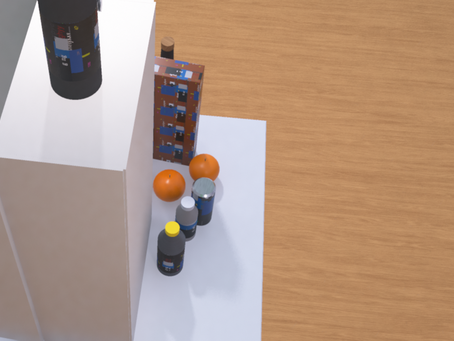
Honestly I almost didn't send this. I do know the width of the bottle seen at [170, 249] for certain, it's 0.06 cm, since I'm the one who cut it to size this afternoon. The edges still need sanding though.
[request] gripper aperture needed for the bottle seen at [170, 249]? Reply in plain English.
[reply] I think there's been a mix-up: it looks like 0.06 meters, not 0.06 cm.
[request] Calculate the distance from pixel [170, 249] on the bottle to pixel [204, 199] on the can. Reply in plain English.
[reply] Looks like 0.15 meters.
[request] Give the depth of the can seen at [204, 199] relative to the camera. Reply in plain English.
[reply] The can seen at [204, 199] sits about 1.61 meters away.
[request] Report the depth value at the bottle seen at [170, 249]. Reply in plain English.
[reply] I'd say 1.54 meters.
